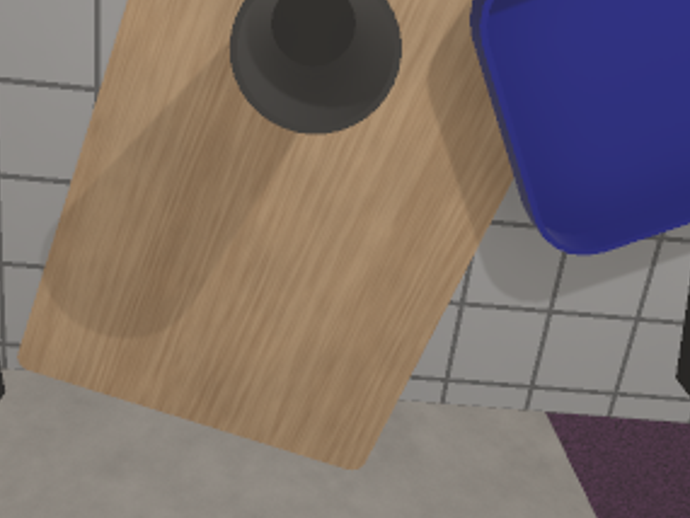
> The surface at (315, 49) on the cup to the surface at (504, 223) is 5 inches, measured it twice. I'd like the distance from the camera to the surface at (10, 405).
29 inches
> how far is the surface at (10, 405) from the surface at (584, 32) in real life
26 inches
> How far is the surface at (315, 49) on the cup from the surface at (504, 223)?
5 inches
